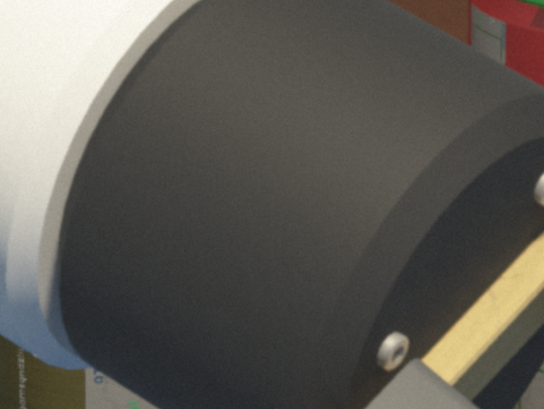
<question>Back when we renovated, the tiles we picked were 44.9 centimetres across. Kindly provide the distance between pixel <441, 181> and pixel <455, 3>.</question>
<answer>approx. 86.9 centimetres</answer>
